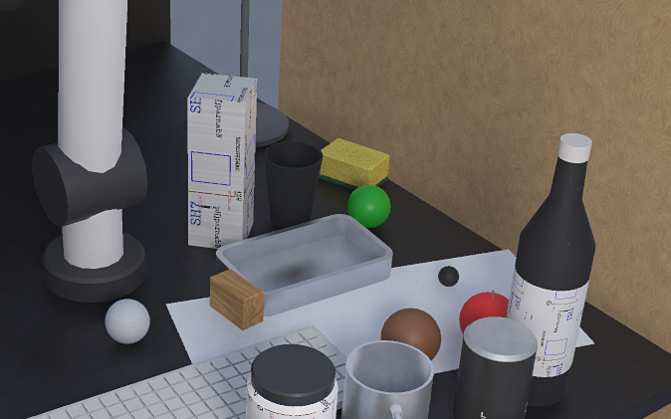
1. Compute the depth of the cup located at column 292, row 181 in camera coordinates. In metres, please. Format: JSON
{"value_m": 1.568}
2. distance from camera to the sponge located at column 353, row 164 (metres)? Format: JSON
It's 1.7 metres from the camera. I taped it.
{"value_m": 1.7}
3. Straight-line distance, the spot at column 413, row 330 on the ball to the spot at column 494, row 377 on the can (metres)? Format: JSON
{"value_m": 0.131}
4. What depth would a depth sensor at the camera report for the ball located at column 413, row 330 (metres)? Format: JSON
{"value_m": 1.337}
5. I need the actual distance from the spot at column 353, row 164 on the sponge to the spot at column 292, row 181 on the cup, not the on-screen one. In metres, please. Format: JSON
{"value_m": 0.153}
